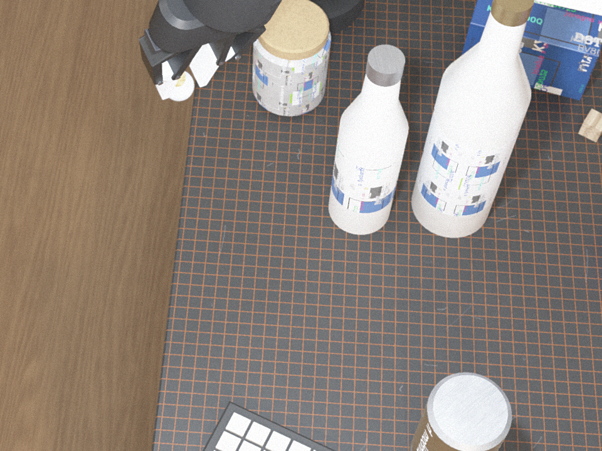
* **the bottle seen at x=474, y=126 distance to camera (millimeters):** 972
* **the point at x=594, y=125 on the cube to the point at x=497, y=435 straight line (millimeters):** 410
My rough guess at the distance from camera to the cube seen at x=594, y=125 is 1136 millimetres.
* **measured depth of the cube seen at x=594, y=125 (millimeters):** 1179
